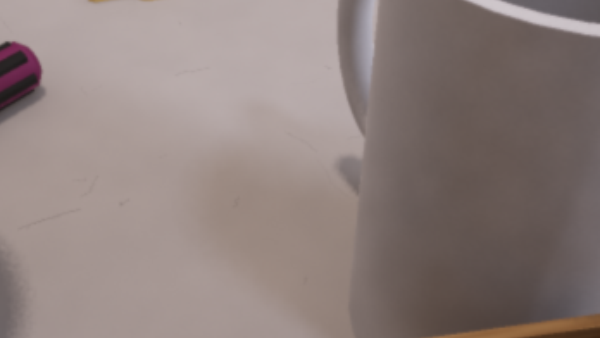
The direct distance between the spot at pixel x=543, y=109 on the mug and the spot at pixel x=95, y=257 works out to 13.9 cm.
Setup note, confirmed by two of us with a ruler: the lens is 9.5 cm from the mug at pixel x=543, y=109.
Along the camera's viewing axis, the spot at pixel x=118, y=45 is 25.7 cm out.
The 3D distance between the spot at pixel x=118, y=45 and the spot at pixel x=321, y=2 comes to 8.5 cm.
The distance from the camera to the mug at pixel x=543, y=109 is 9.5 cm.
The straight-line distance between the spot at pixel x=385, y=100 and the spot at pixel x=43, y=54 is 17.8 cm.
